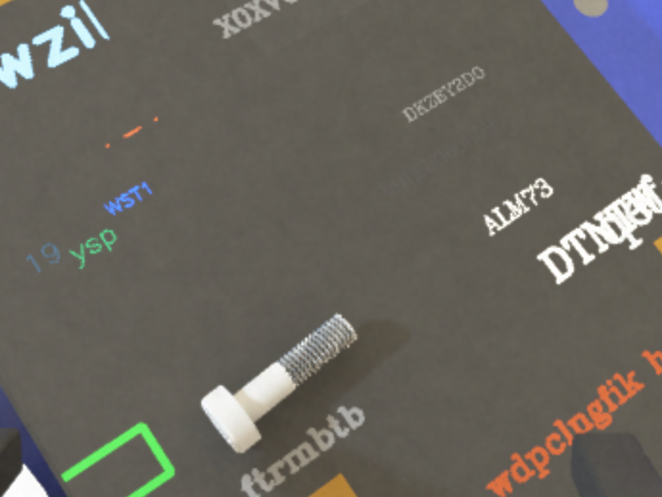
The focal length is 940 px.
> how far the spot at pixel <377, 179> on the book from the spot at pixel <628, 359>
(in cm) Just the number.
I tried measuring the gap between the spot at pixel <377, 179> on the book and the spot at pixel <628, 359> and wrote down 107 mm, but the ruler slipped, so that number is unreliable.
6
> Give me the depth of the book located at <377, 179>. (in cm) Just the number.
18.5
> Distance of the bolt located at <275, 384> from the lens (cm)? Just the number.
16.2
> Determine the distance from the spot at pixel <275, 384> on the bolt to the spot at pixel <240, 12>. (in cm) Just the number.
7.9
